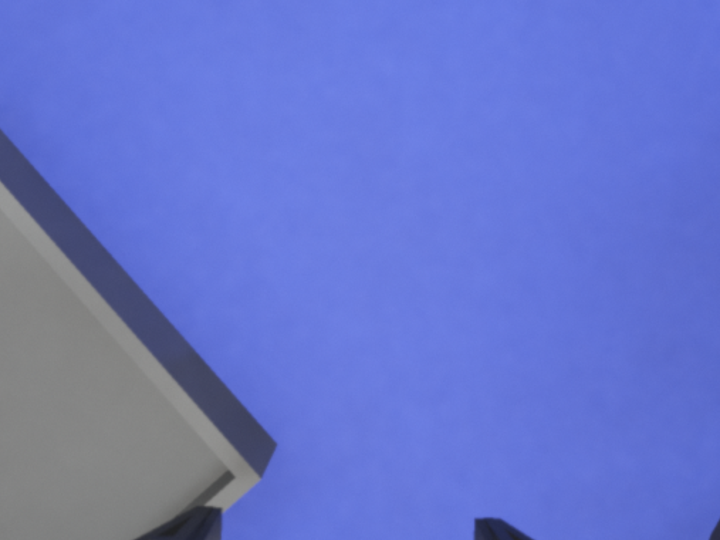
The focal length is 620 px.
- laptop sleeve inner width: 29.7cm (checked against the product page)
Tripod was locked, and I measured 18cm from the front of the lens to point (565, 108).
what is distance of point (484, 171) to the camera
18cm
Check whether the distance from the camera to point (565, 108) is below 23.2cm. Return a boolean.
true
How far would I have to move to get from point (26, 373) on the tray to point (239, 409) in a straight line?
6.4cm
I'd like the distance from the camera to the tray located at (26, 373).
17.8cm
